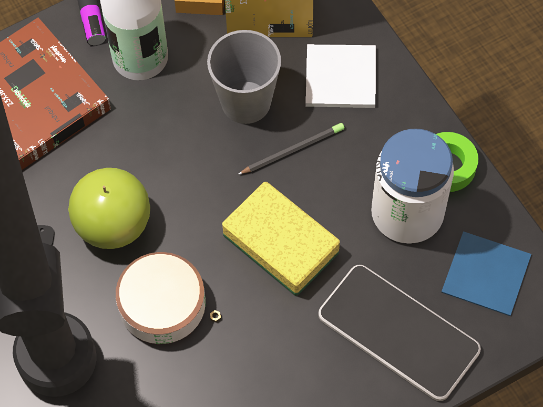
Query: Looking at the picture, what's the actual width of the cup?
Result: 0.07 m
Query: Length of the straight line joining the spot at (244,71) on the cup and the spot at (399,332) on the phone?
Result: 0.32 m
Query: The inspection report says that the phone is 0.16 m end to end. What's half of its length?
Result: 0.08 m
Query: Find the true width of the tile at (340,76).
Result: 0.08 m
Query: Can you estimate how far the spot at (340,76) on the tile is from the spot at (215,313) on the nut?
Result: 0.32 m
